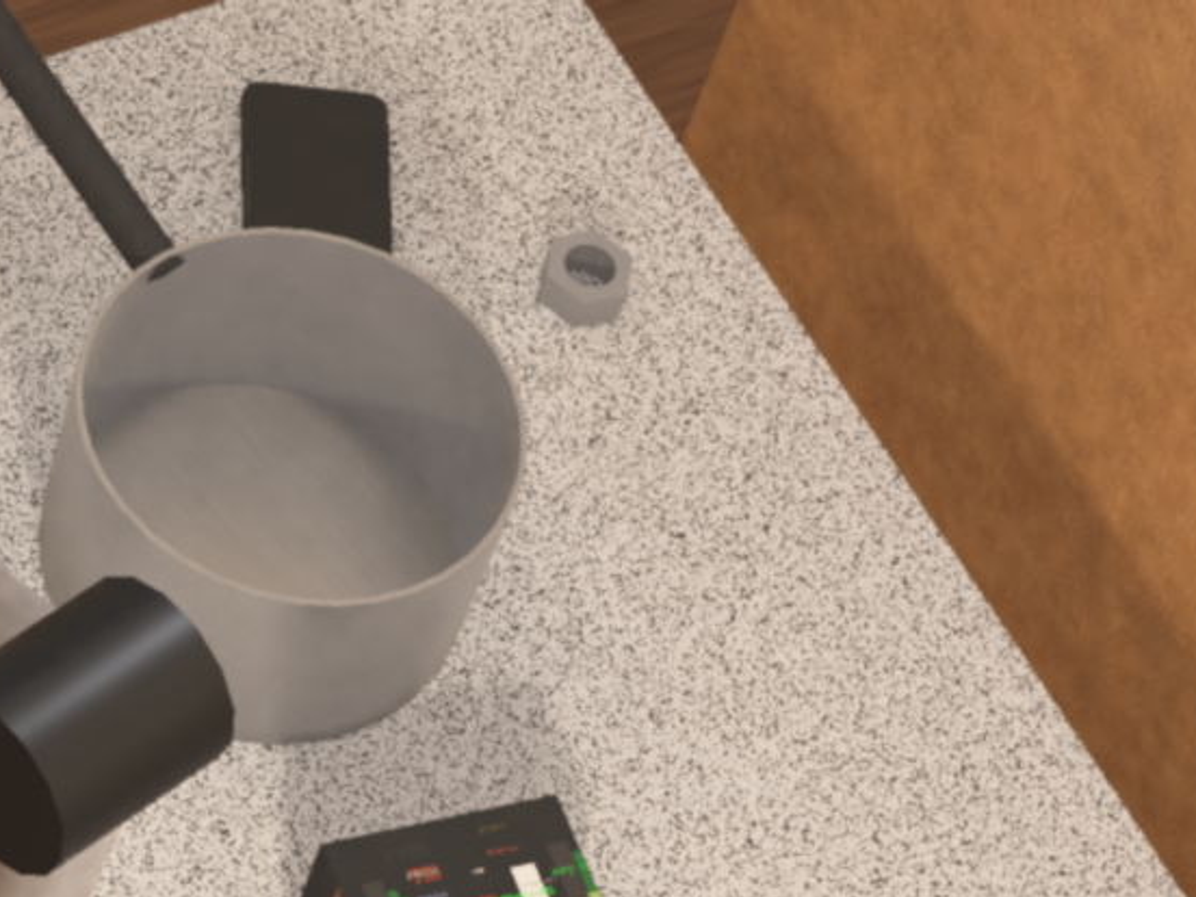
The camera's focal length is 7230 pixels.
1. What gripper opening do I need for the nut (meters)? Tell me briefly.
The span of the nut from edge to edge is 0.04 m.
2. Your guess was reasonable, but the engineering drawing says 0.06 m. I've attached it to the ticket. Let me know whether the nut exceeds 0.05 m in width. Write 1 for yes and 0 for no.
1
